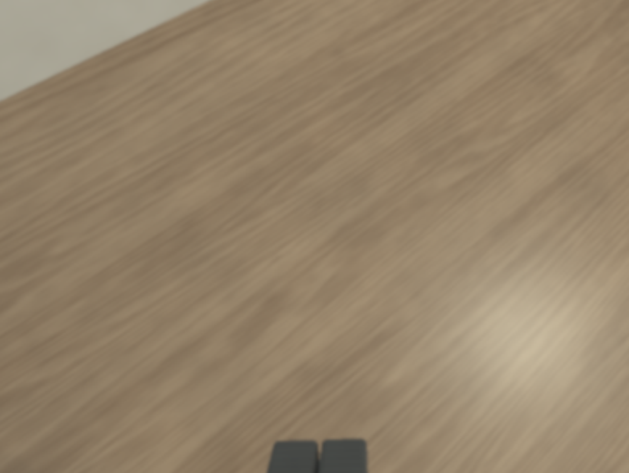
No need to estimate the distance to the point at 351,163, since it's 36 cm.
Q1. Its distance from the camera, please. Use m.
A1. You said it's 0.36m.

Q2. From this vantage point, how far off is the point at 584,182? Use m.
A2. The camera is 0.382m from the point at 584,182.

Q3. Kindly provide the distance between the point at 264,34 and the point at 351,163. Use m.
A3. 0.095m

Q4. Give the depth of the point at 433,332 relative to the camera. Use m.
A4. Depth: 0.333m.

